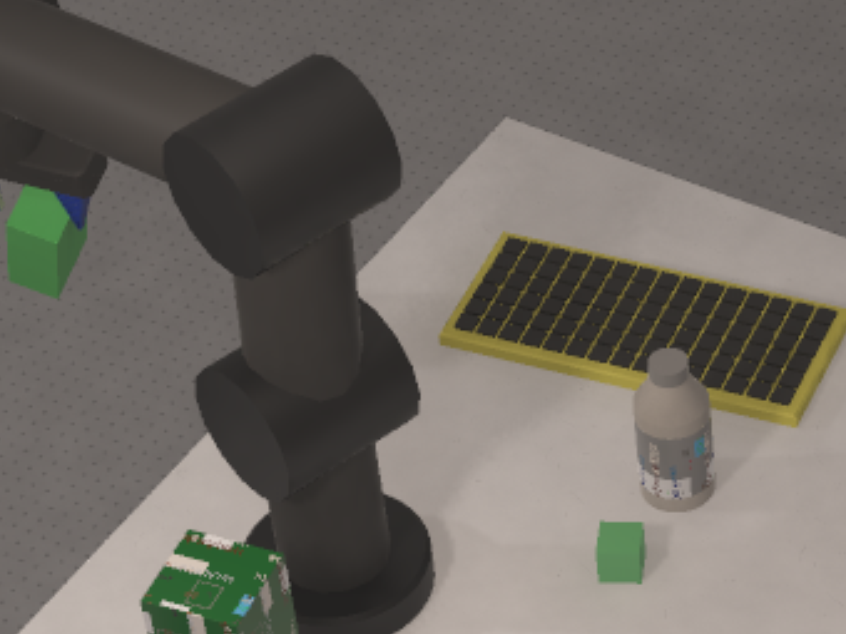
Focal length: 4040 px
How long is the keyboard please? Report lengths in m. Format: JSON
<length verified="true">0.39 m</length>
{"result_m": 0.39}
